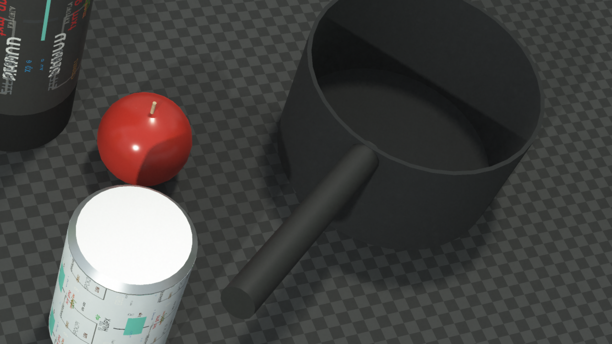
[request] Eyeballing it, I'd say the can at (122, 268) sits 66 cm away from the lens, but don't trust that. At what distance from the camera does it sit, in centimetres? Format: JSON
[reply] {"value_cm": 73.8}
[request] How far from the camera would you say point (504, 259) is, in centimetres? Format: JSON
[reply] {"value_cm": 95.4}
